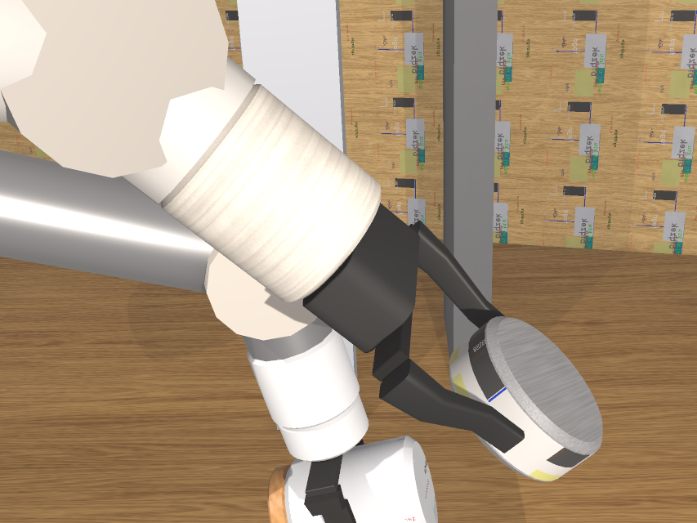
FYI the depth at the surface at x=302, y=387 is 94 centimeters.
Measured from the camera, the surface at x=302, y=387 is 94 centimeters away.
